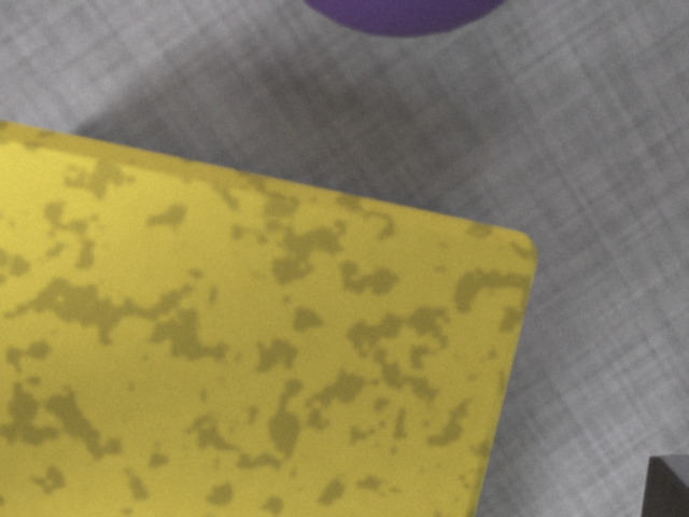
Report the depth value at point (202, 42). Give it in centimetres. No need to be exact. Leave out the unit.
8

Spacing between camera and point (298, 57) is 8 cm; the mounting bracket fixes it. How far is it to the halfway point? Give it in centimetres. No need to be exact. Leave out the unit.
4

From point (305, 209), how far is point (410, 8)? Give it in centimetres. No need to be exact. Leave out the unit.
2

